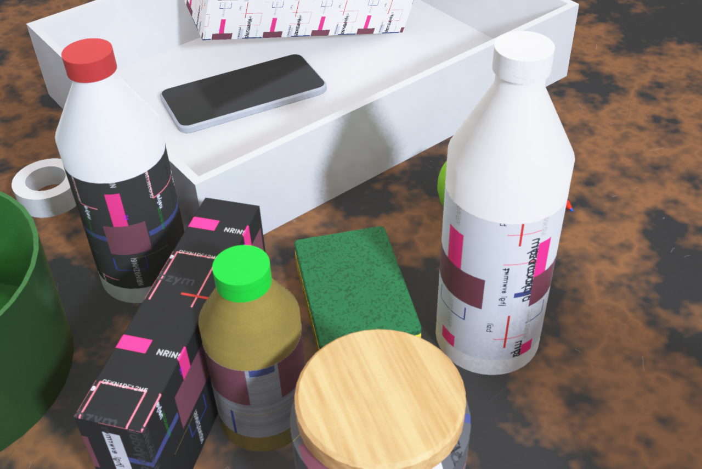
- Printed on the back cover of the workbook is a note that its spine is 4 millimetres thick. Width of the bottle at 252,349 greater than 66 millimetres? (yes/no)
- no
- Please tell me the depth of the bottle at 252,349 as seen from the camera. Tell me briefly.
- The distance between the lens and the bottle at 252,349 is 442 millimetres.
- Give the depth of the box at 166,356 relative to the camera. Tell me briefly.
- Relative to the camera, the box at 166,356 sits at a depth of 450 millimetres.
